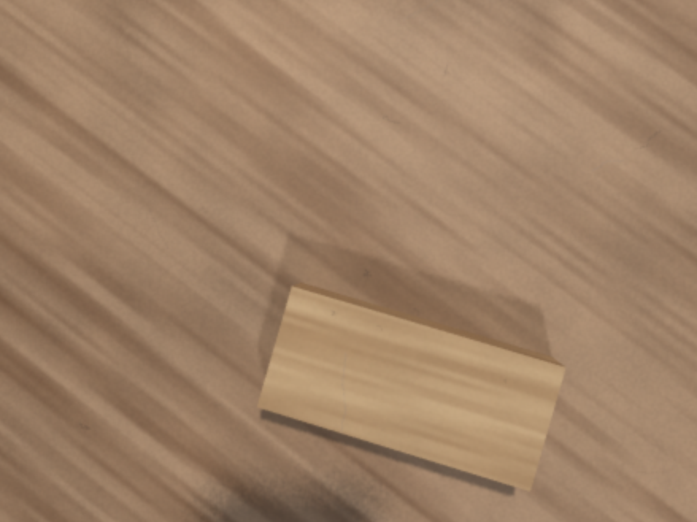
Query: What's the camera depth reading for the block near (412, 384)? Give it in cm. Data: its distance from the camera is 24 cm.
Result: 24 cm
